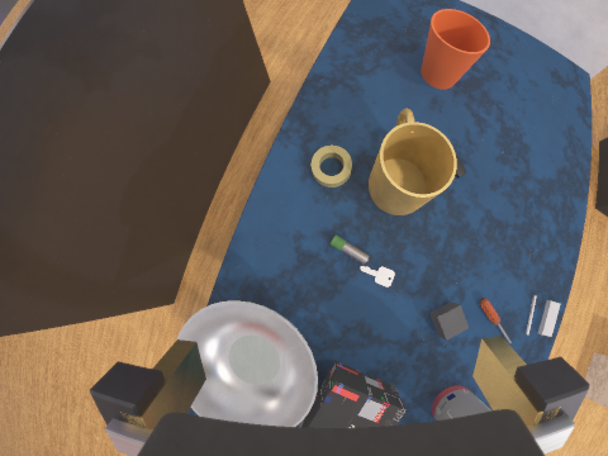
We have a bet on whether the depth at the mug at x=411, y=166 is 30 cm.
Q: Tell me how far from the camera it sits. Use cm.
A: 38.2
